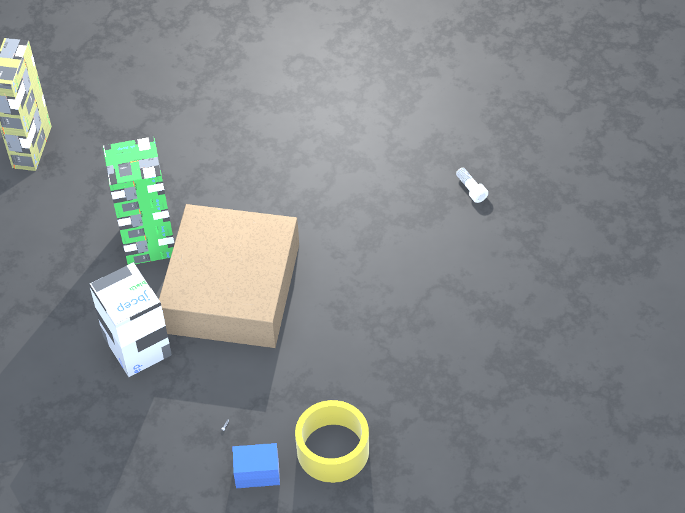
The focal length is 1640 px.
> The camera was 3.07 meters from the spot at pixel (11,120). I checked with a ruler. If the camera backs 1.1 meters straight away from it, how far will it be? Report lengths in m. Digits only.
4.17
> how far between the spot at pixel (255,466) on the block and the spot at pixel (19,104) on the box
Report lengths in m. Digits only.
0.84
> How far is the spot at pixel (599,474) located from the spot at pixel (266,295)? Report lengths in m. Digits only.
0.65
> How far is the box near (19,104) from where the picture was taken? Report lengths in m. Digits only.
3.04
